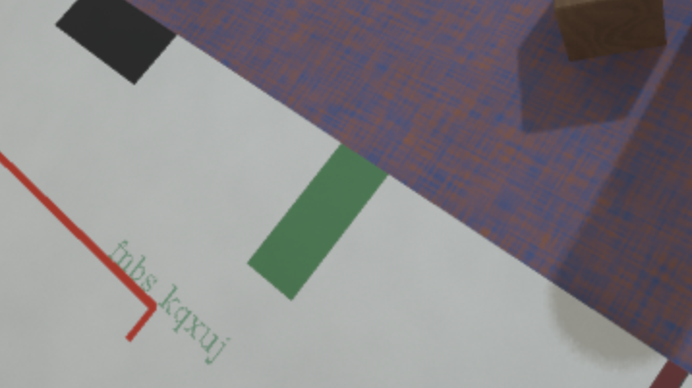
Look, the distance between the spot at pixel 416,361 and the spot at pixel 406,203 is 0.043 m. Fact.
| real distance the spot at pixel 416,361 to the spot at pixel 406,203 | 0.043 m |
